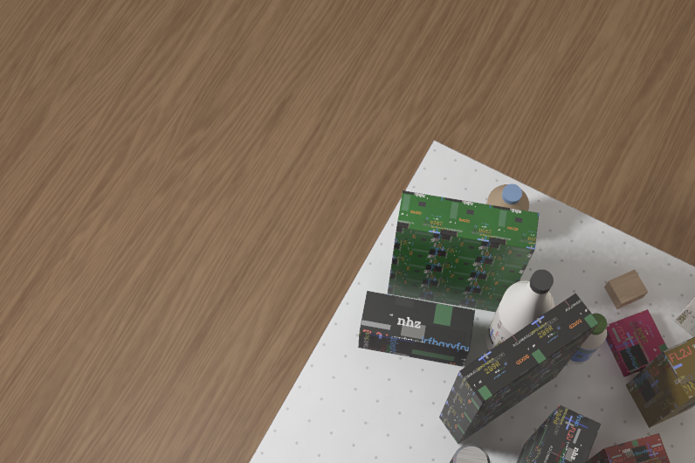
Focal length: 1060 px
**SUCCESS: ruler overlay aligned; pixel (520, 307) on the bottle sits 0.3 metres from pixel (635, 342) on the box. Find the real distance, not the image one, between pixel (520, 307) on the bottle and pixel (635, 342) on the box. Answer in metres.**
I get 0.3 metres.

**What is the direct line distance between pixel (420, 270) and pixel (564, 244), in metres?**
I get 0.3 metres.

